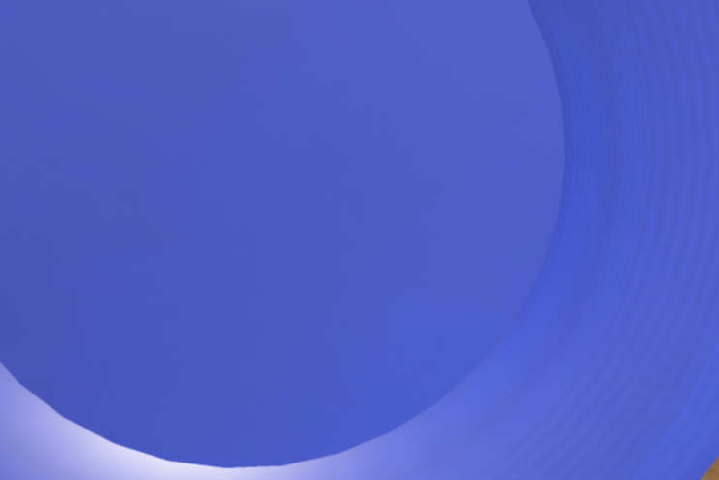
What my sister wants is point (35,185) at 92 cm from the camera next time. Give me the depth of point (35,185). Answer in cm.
70.1 cm.

